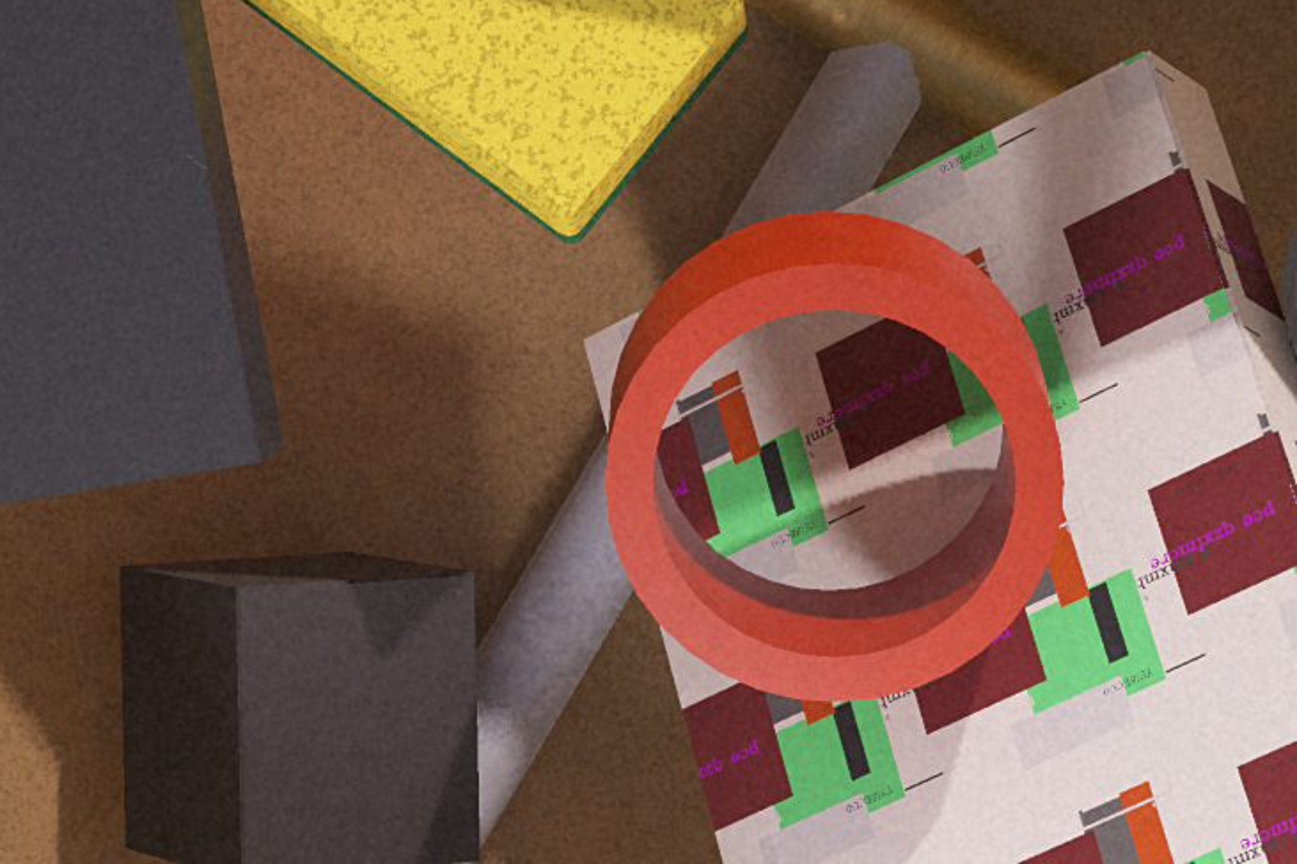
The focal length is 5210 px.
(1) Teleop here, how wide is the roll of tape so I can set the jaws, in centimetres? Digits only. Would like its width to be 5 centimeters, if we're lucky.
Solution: 9.5
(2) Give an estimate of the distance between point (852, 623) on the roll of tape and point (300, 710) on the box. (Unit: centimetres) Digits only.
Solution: 13.6
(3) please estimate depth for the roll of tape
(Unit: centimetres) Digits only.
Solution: 112.7
